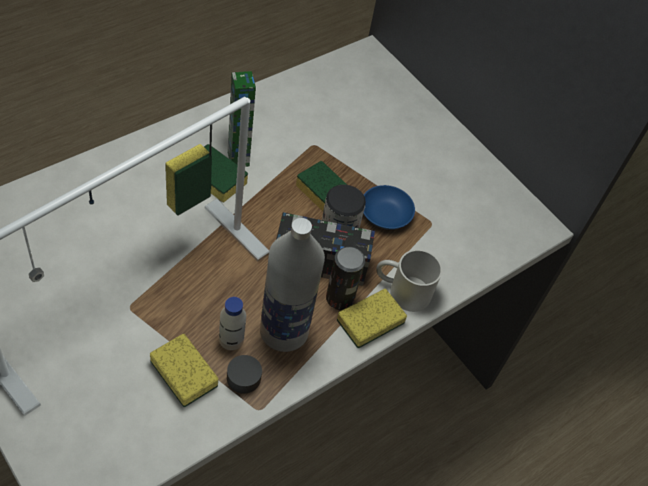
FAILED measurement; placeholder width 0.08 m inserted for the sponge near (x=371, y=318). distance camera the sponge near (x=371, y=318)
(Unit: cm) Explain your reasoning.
True size ~ 7.3 cm
Edge pixels: (362, 300), (381, 335)
Size in pixels = sqrt((381 - 362)**2 + (335 - 300)**2) = 40 px
Focal length ~ 880 px
Depth = focal length * true size / size in pixels = 880 * 7.3 / 40 = 160.6 cm
